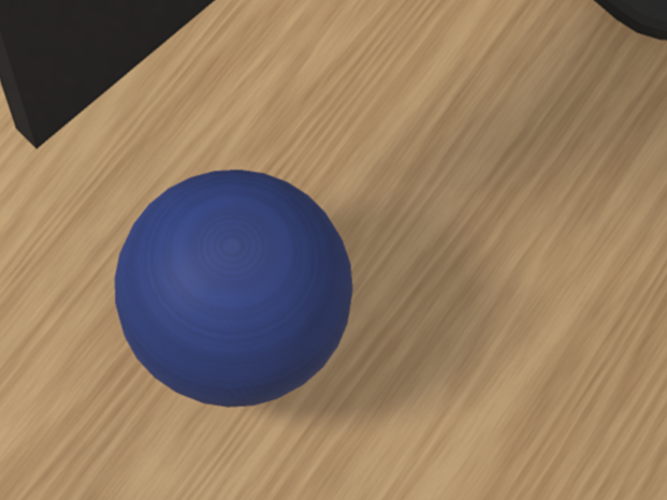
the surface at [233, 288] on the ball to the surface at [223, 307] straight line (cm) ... 0.6
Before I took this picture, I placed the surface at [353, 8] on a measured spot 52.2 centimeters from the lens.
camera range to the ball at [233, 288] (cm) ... 41.7
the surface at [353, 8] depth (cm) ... 52.2
